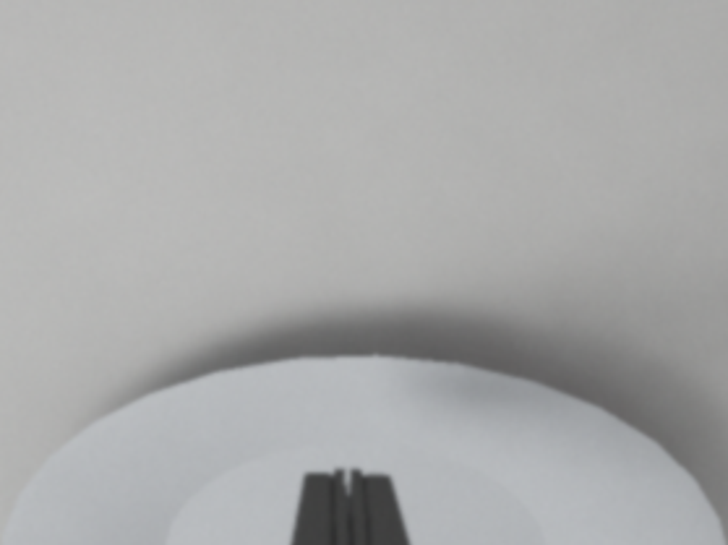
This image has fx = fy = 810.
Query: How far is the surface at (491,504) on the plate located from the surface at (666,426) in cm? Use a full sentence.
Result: A string stretched from the surface at (491,504) on the plate to the surface at (666,426) would measure 4.5 cm.
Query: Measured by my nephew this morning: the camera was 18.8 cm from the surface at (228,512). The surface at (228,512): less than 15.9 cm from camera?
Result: No
